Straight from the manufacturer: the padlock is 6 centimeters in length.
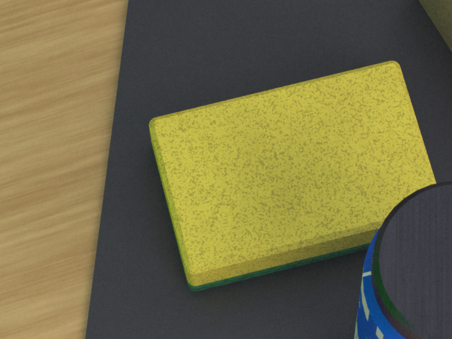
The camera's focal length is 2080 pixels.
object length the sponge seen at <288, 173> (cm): 10.1
